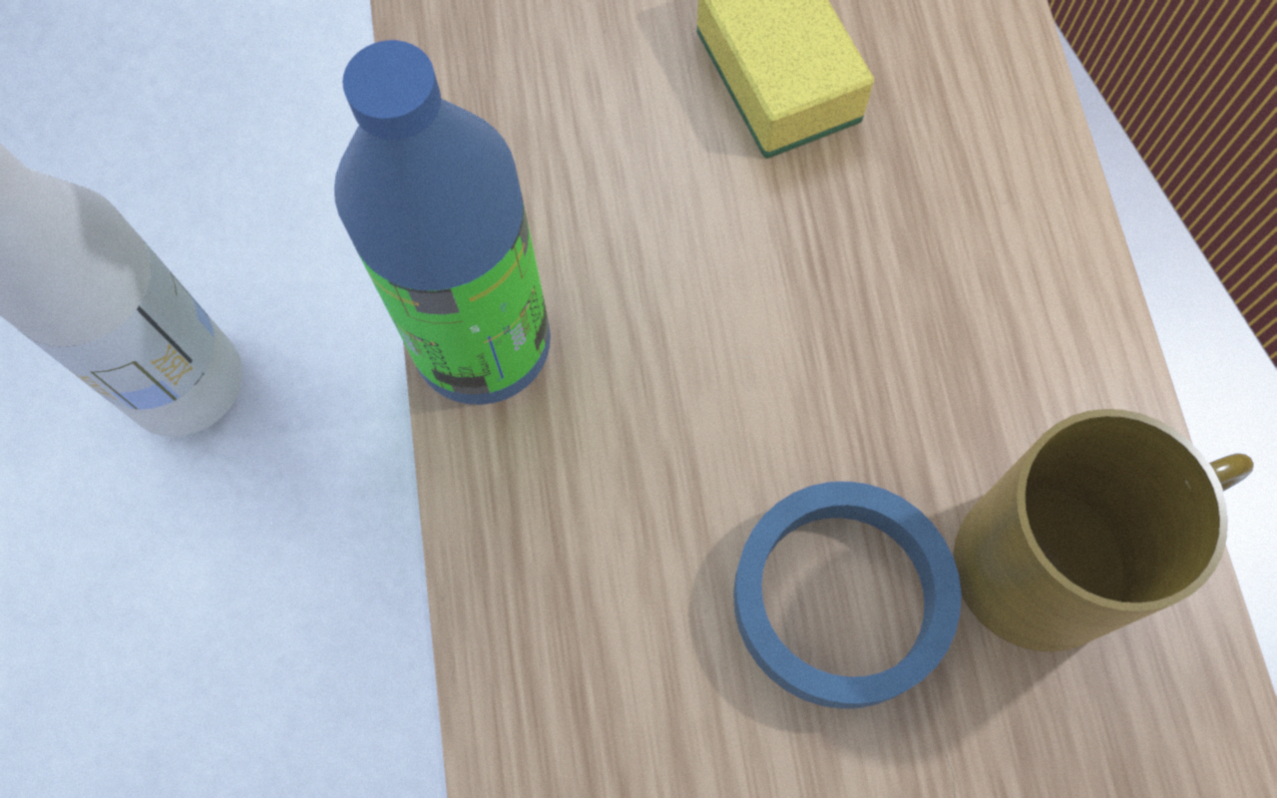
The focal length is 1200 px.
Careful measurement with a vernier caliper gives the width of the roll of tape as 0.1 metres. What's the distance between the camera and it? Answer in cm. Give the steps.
True size = 10.0 cm (as stated)
Edges: (752, 656), (938, 532)
Size in pixels = sqrt((938 - 752)**2 + (656 - 532)**2) = 224 px
Depth = focal length * true size / size in pixels = 1200 * 10.0 / 224 = 53.6 cm
